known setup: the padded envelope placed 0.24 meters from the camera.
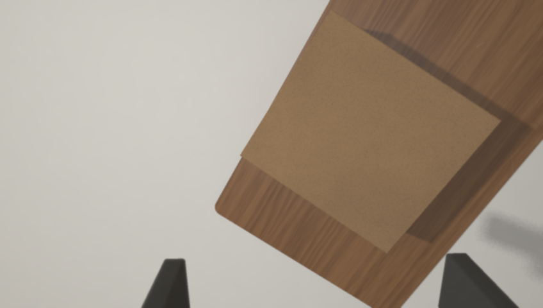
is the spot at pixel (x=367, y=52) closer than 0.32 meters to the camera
Yep.
